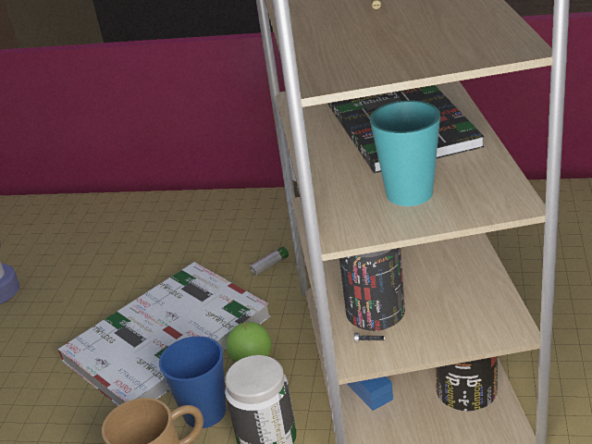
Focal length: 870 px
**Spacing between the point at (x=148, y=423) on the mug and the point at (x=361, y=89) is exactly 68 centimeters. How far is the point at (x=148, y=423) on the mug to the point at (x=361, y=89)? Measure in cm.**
68 centimeters

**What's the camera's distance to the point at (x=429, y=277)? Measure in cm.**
129.5 centimeters

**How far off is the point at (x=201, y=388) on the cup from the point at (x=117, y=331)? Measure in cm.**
30.5 centimeters

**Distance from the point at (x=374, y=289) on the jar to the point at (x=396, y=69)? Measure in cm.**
33.2 centimeters

